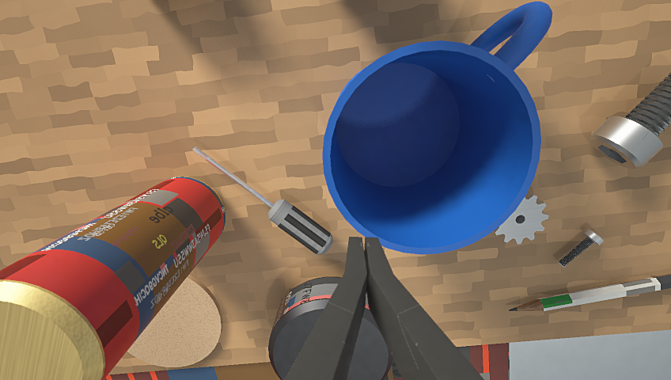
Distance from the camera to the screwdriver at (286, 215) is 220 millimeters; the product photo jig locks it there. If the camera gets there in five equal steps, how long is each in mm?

44 millimeters

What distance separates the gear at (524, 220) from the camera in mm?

219 millimeters

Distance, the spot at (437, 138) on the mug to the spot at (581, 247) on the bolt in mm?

123 millimeters

